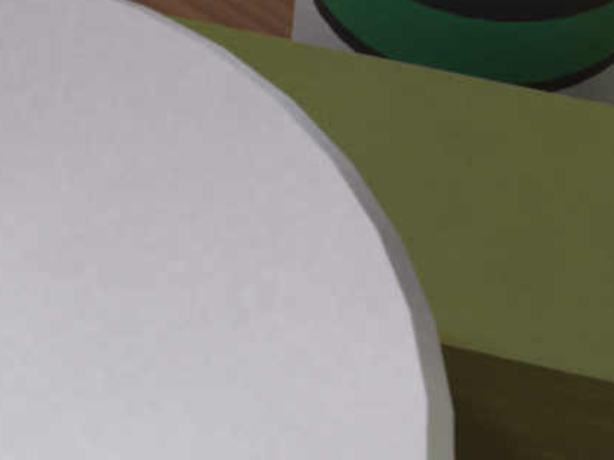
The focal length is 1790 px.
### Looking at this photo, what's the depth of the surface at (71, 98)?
12.9 cm.

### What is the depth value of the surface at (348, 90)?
22.9 cm.

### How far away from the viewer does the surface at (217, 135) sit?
12.8 cm.

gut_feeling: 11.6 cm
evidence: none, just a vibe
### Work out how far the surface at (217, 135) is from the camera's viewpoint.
12.8 cm.

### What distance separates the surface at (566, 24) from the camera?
24 cm.

